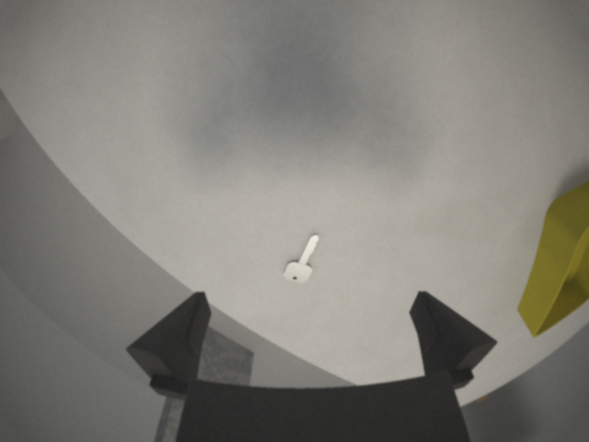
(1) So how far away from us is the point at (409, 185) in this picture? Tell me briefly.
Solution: 166 millimetres.
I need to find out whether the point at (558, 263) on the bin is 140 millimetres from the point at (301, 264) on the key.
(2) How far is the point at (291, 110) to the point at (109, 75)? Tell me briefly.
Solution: ~135 millimetres
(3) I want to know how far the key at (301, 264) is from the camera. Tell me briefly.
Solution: That's 202 millimetres.
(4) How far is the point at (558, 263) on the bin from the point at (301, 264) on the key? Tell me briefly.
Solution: It comes to 276 millimetres.
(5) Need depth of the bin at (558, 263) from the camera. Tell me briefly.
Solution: 159 millimetres, roughly.
